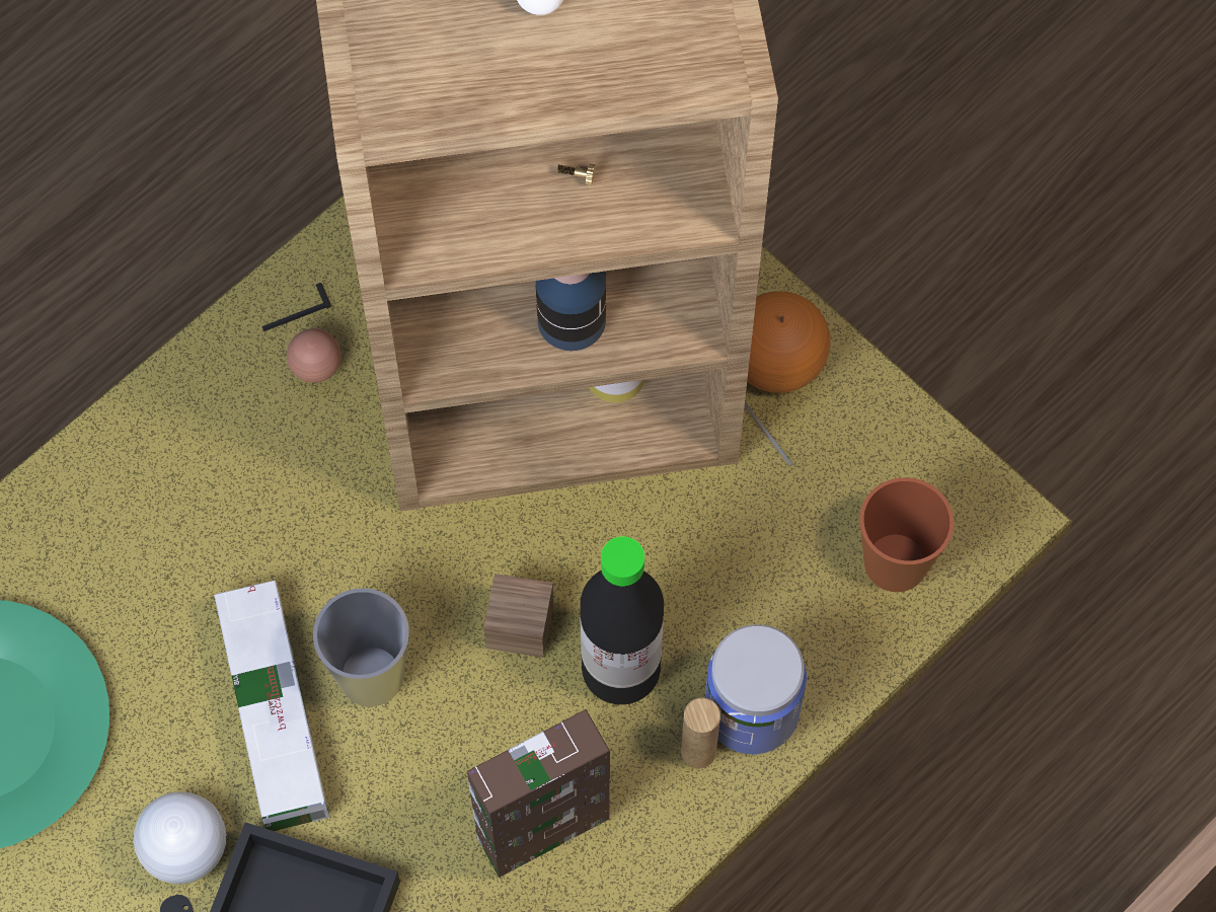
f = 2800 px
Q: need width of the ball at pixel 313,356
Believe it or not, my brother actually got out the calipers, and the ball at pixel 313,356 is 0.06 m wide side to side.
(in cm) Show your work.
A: Physical span: about 6.0 cm, as given
There's nothing to calculate: the width is 6.0 cm.
